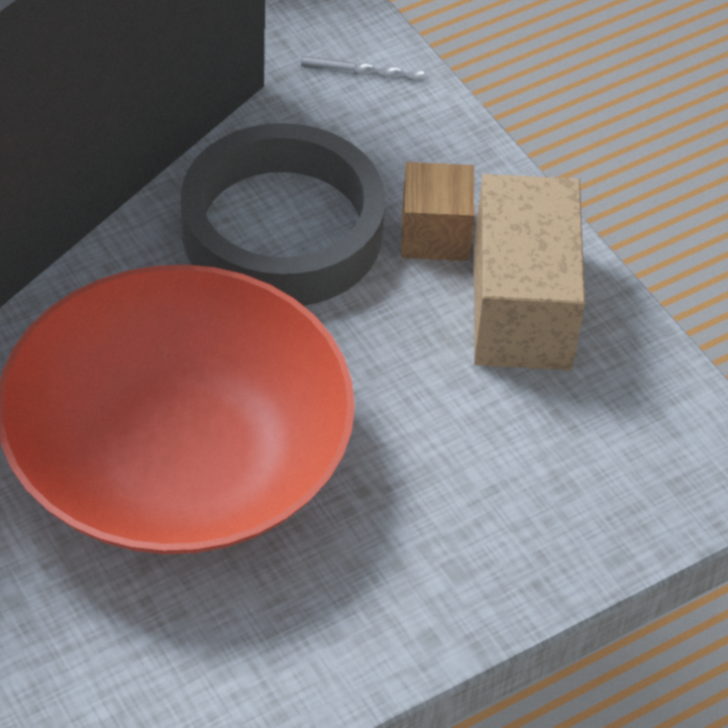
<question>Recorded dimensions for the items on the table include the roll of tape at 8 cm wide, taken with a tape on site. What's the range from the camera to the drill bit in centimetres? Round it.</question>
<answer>~90 cm</answer>
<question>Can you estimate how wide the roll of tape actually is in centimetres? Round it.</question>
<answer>8 cm</answer>
